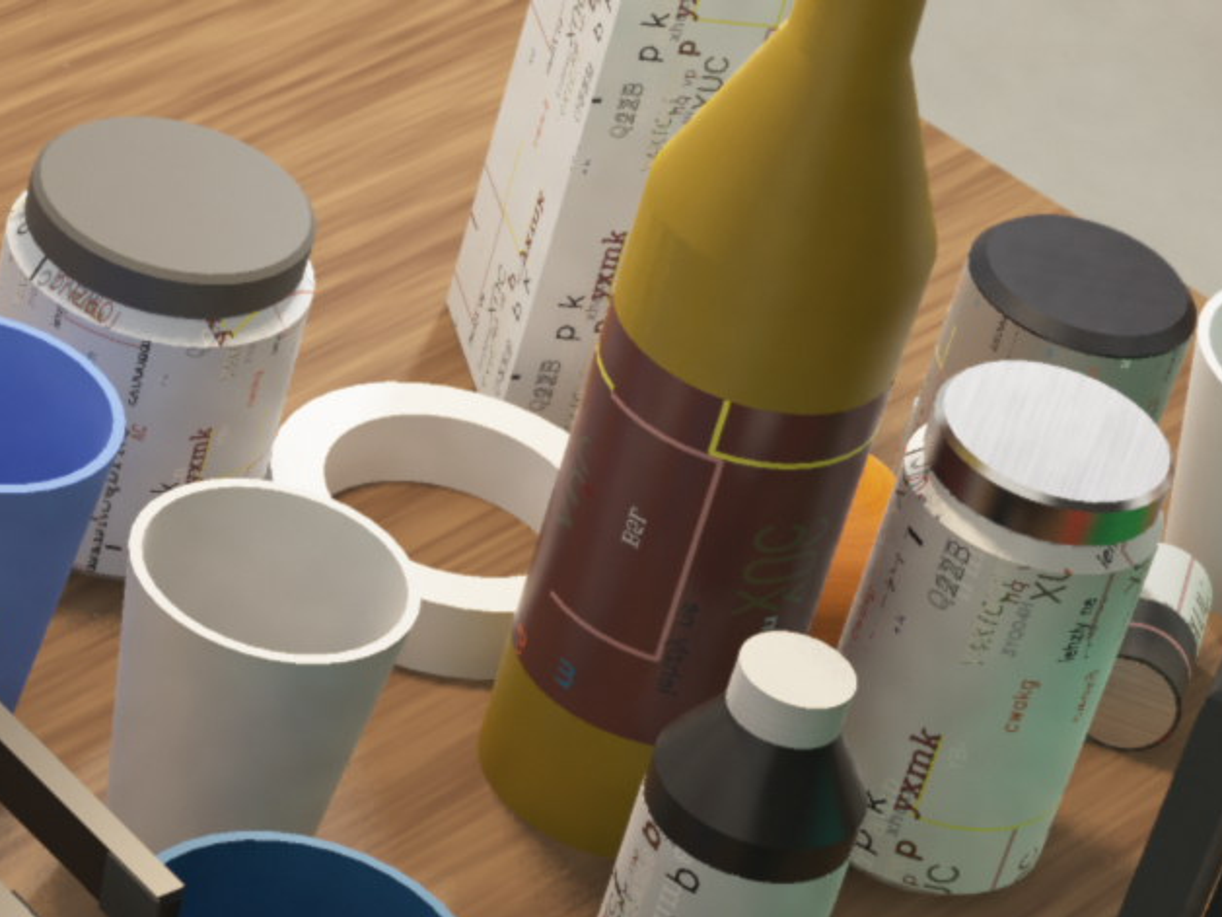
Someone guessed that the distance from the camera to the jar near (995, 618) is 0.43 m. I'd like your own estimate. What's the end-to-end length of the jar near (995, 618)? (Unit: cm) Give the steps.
Depth ≈ 150.3 cm
Endpoints: (885, 880), (1080, 373)
Size in the image = √((1080 - 885)² + (880 - 373)²) = 543 px
Focal length ≈ 5640 px
Physical size = depth × size in the image / focal length = 150.3 × 543 / 5640 = 14.5 cm
